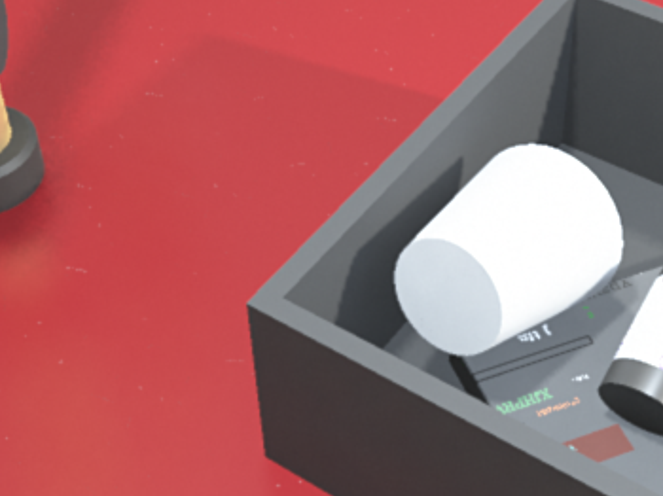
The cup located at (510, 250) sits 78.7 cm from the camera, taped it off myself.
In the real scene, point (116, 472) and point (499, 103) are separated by 32 cm, point to point.
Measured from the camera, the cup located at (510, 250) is 78.7 cm away.
